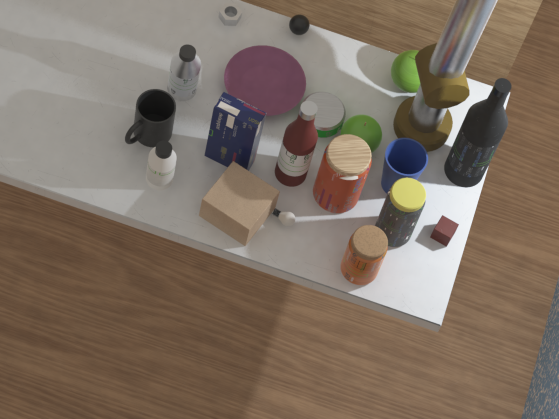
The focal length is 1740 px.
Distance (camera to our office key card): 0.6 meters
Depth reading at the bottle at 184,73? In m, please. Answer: around 3.18 m
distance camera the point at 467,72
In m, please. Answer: around 3.78 m
